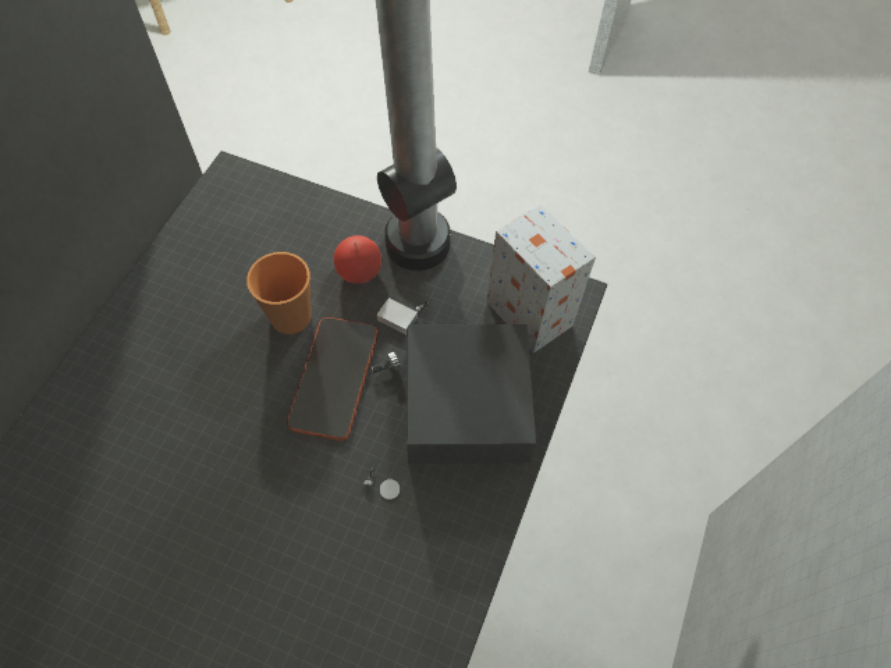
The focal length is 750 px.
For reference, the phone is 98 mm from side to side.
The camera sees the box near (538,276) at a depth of 1056 mm.
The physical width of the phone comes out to 98 mm.
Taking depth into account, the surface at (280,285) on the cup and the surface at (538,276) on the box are 432 mm apart.
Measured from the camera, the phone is 1174 mm away.
